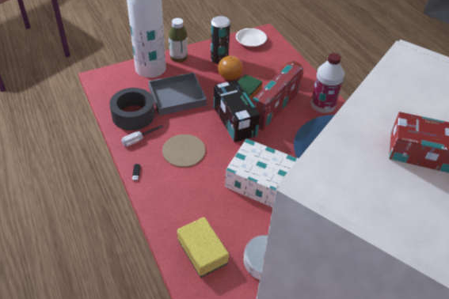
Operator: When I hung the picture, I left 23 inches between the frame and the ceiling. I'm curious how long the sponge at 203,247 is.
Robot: 4 inches
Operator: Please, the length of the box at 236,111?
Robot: 6.1 inches
